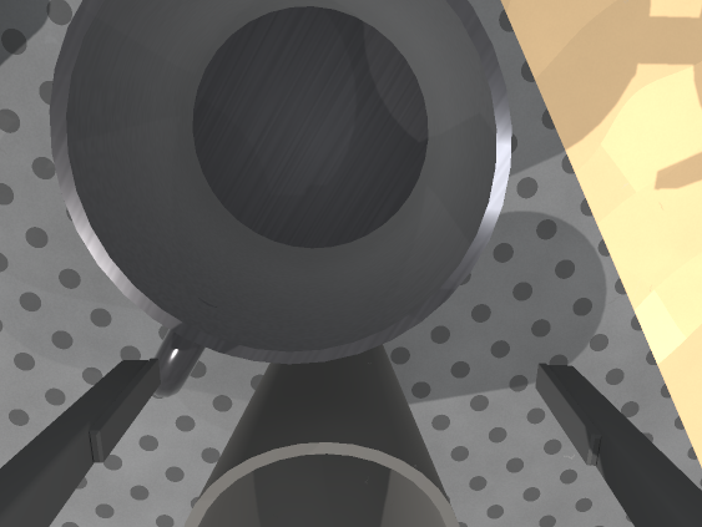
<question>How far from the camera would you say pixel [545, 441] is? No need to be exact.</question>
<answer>Roughly 23 cm.</answer>
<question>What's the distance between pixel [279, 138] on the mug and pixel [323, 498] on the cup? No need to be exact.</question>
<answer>Roughly 13 cm.</answer>
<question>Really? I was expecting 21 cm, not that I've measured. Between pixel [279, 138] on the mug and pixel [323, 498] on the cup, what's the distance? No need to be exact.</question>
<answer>Roughly 13 cm.</answer>
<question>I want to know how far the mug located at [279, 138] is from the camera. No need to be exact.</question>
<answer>Roughly 18 cm.</answer>
